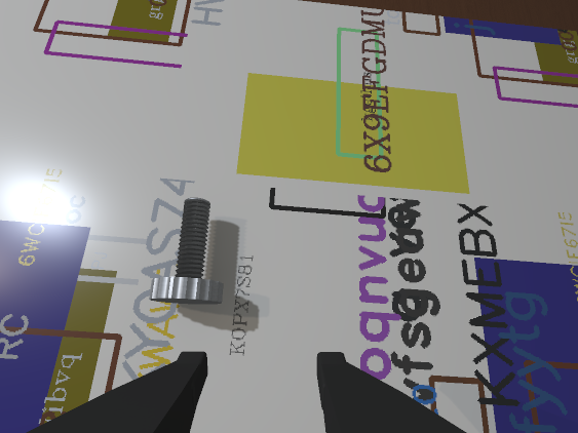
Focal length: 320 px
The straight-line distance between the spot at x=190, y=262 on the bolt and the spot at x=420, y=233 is 15 cm.
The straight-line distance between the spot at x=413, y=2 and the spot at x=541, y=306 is 145.6 cm.
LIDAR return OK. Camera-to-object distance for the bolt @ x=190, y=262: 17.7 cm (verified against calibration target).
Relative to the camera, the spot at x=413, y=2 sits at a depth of 133.3 cm.
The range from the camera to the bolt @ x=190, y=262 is 17.7 cm.
